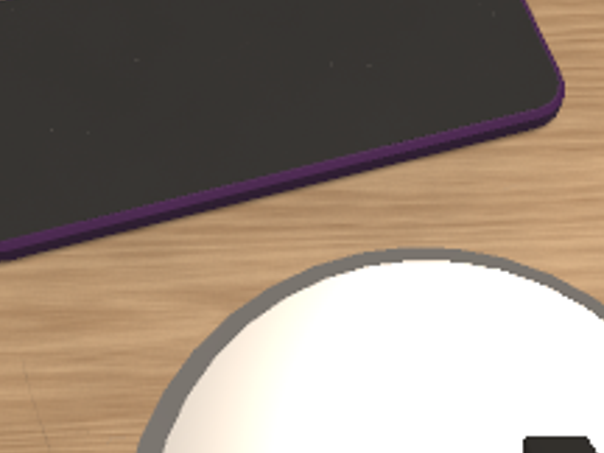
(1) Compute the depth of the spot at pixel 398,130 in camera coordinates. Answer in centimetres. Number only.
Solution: 27.3
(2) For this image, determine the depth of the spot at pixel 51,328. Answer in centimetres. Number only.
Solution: 25.8
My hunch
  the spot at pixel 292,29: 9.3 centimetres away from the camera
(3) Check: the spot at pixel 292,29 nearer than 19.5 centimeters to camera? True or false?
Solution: False.
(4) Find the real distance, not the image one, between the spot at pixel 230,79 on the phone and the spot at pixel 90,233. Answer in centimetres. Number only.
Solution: 5.2
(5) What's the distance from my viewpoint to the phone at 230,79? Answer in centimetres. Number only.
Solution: 28
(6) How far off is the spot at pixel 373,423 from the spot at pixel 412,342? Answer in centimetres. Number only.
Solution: 1.1
